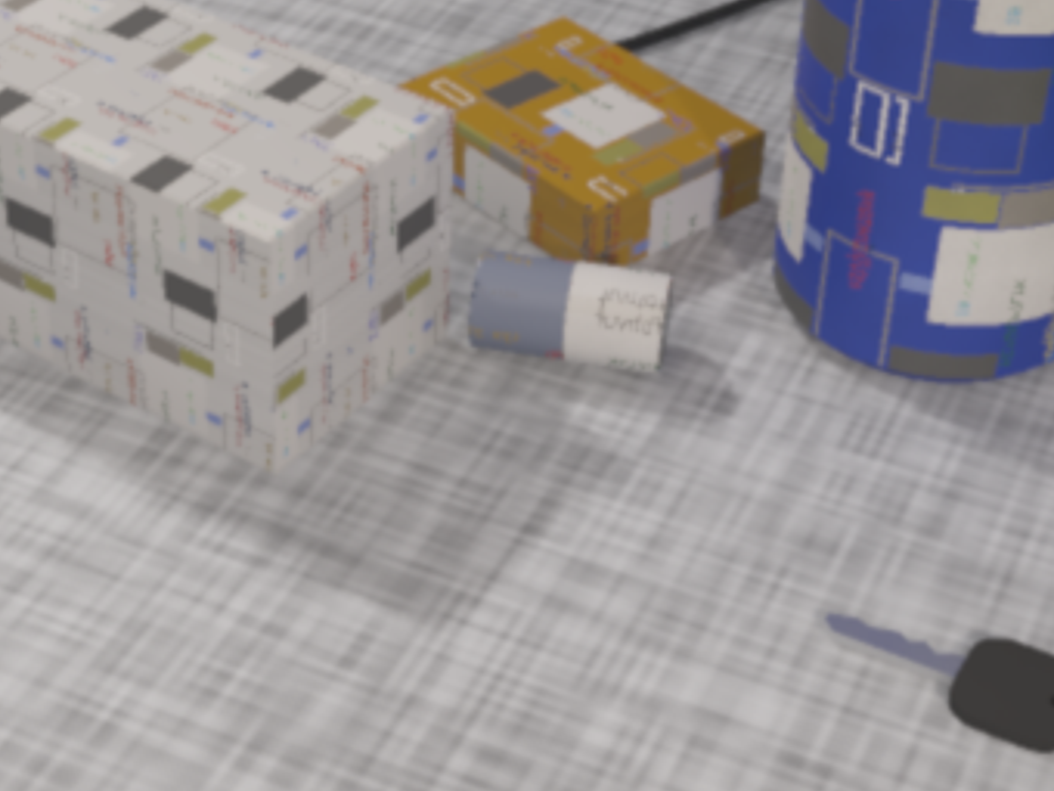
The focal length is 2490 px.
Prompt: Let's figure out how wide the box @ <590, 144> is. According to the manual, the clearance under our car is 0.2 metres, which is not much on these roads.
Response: 0.092 metres

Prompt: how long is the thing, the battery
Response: 0.05 metres

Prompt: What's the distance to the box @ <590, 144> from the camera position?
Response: 0.694 metres

